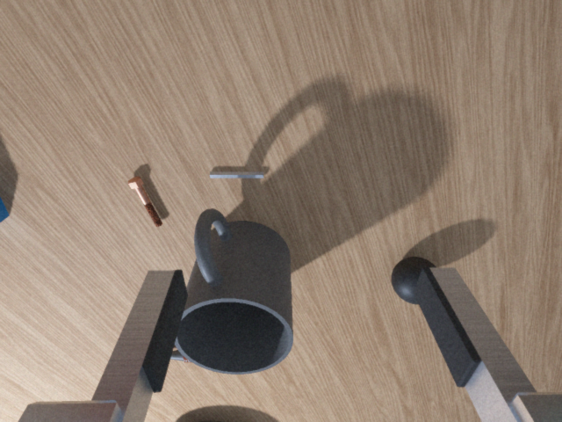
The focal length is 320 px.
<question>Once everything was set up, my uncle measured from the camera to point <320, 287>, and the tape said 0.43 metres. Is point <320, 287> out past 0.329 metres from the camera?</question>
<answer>Yes.</answer>
